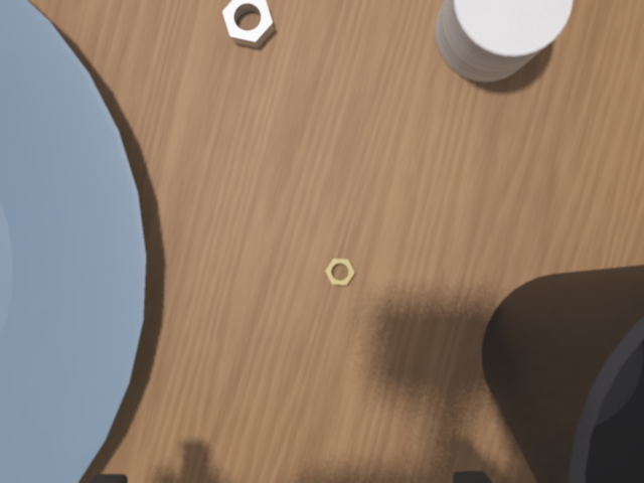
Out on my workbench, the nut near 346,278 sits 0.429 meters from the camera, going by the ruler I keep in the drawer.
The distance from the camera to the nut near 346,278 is 0.429 meters.
